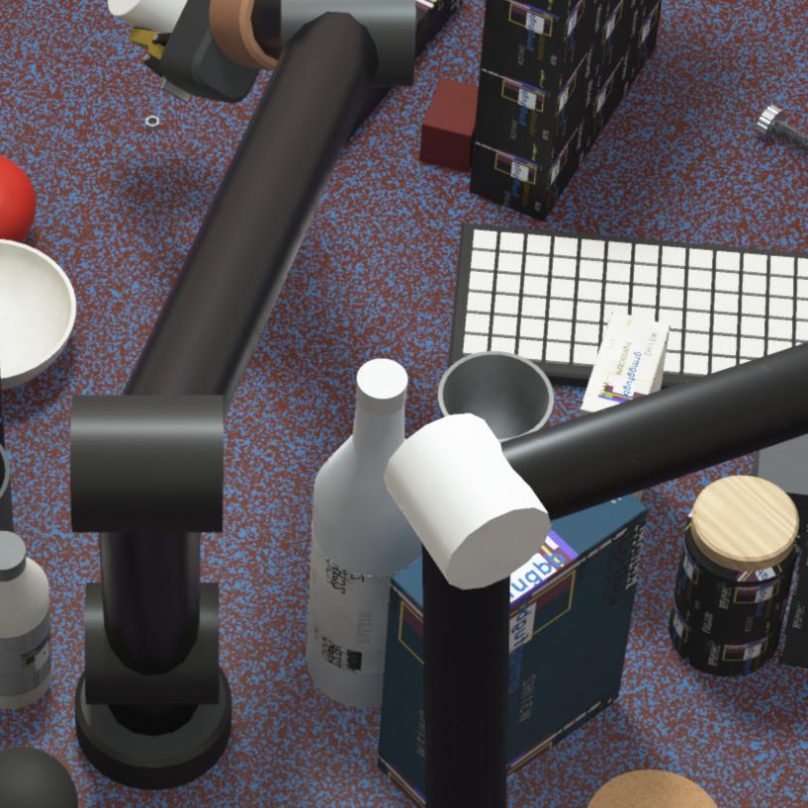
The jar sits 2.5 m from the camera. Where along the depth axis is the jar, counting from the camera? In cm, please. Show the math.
Depth ≈ 250.0 cm (from the question)
So the depth is 250.0 cm.
